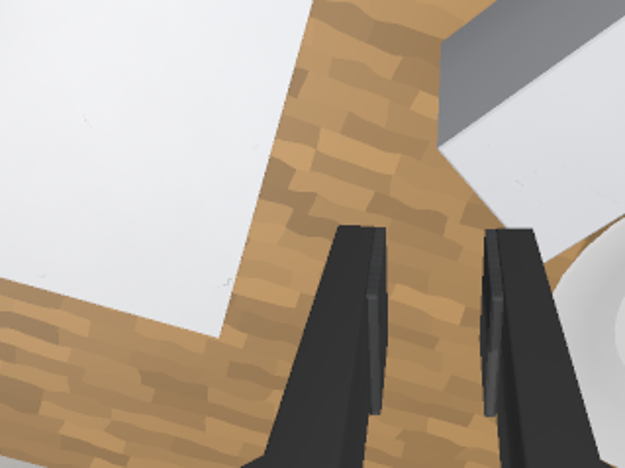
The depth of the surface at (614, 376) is 376 mm.
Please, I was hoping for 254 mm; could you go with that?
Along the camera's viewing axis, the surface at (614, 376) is 376 mm out.
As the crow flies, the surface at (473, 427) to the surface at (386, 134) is 175 mm.
